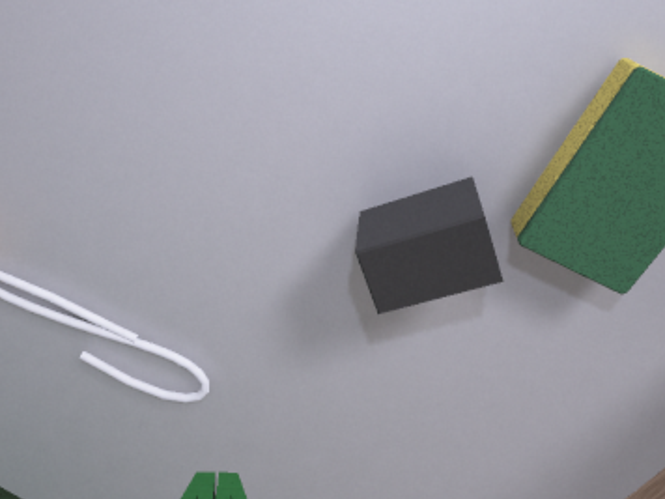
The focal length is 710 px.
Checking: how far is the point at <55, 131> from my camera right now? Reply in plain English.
The point at <55, 131> has a depth from the camera of 0.4 m.
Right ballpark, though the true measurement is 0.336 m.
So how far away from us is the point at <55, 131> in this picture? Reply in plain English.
The z-distance from the camera to the point at <55, 131> is 0.336 m.
